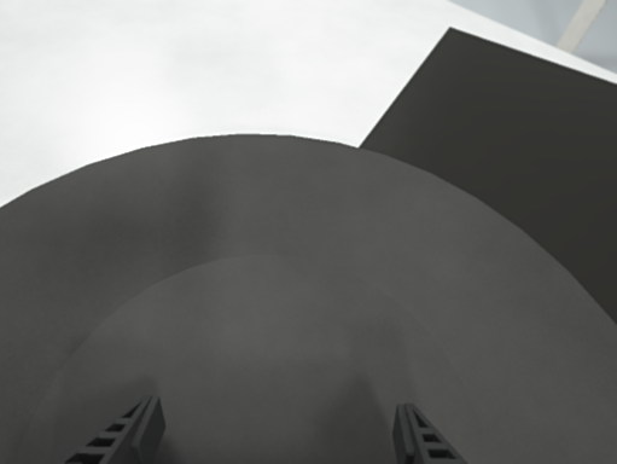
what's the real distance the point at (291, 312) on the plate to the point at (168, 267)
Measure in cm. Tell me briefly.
Somewhere around 5 centimetres.

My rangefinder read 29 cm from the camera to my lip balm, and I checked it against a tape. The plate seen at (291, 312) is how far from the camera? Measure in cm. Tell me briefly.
Close to 14.7 centimetres.

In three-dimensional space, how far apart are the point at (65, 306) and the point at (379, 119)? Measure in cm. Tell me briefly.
Looks like 17.8 centimetres.

